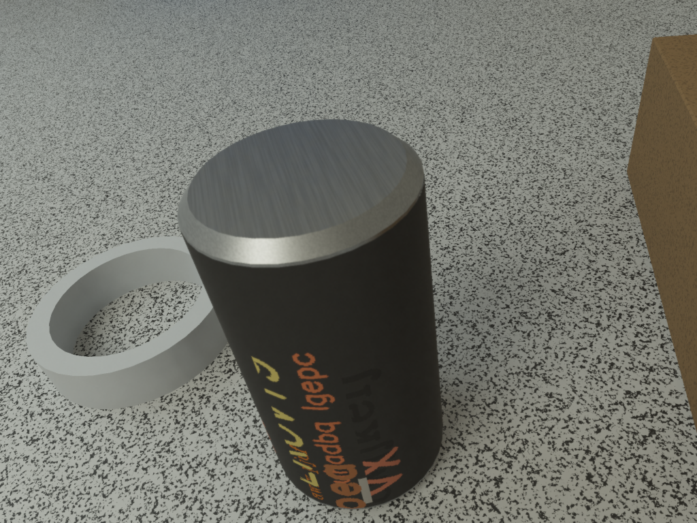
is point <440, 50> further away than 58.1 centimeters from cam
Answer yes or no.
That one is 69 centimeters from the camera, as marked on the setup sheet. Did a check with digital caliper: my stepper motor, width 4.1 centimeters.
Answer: yes
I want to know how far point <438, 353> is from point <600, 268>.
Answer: 12.5 centimeters
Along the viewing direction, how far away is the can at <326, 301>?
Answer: It's 17.1 centimeters away.
